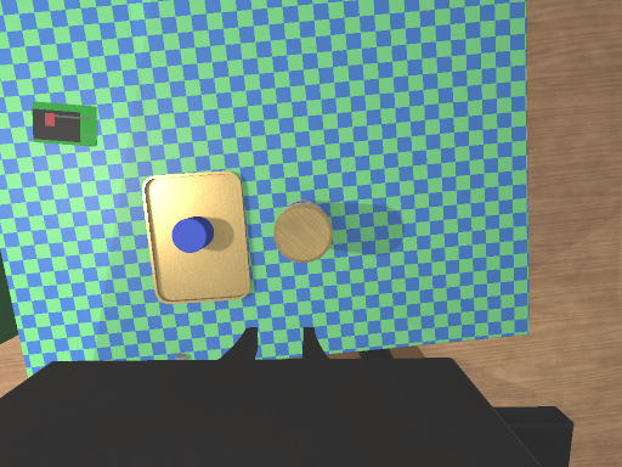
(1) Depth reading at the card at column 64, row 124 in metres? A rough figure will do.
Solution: Roughly 0.47 m.
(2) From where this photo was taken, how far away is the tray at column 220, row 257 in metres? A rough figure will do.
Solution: Roughly 0.5 m.
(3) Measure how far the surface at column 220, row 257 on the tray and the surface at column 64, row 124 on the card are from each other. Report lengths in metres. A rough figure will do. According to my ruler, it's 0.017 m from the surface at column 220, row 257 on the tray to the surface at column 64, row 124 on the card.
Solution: 0.017 m can't be right. It looks like about 0.28 m.
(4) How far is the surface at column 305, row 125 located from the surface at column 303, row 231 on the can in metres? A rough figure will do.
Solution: Roughly 0.18 m.
